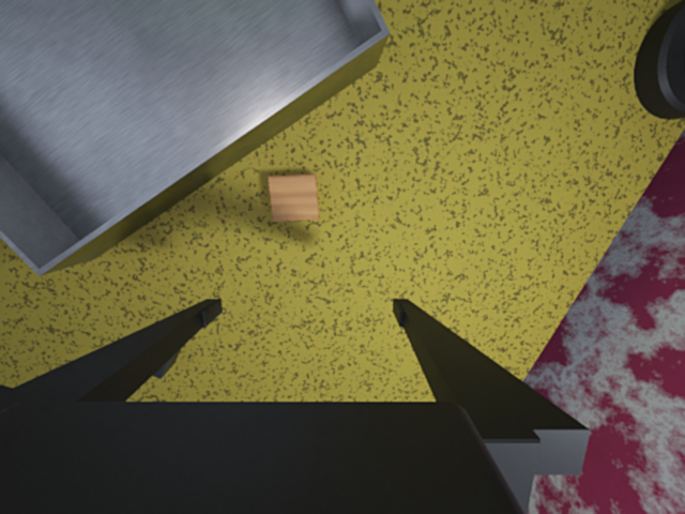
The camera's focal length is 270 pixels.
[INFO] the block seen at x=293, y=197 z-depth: 21.6 cm
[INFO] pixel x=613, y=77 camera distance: 22.5 cm
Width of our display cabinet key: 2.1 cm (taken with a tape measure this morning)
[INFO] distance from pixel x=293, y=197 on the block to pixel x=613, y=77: 28.7 cm
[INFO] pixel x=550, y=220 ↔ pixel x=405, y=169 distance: 14.9 cm
